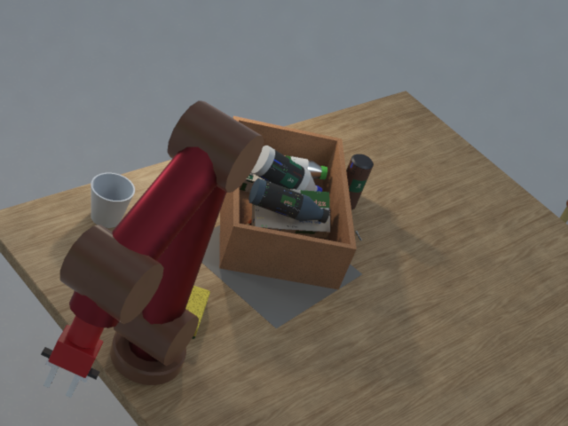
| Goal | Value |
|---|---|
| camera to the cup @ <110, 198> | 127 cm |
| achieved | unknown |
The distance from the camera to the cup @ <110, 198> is 221 cm.
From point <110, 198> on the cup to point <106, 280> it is 72 cm.
